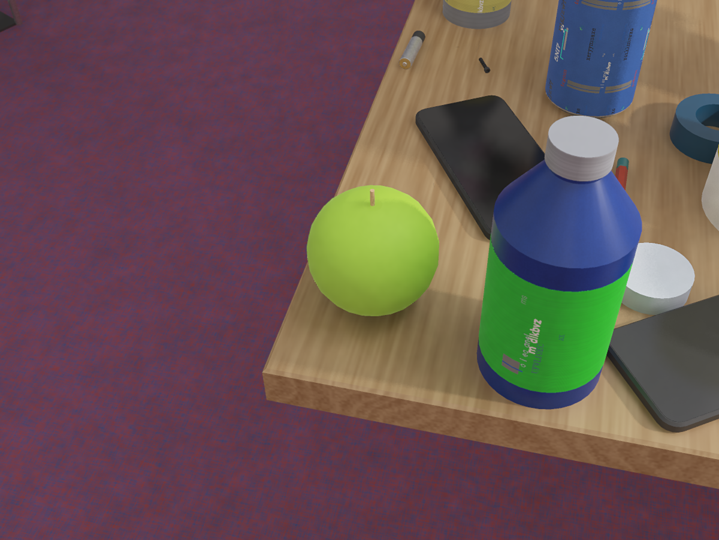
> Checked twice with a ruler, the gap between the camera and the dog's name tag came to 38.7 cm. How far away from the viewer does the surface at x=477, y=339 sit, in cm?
49.7
